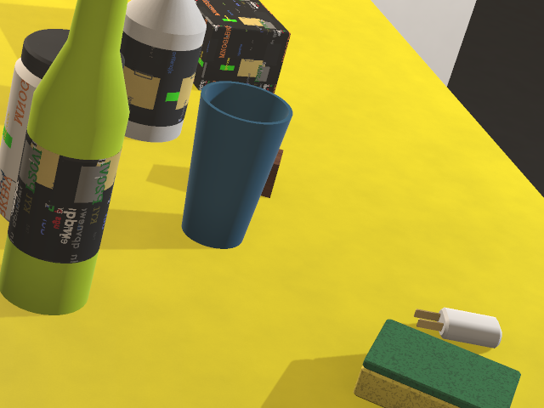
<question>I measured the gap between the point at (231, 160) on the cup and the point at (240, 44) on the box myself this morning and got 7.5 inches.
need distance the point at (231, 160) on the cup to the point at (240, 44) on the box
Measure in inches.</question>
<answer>7.5 inches</answer>
